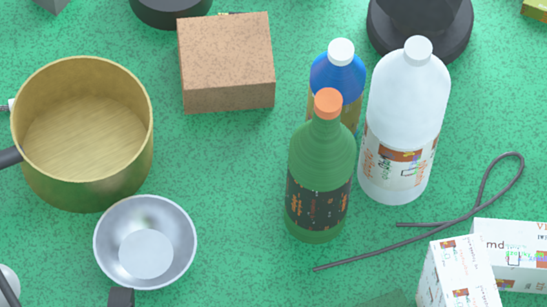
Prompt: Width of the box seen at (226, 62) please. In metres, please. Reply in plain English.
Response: I'd estimate 0.11 meters.

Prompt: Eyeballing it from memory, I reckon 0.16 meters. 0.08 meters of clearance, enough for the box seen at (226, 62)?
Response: No.

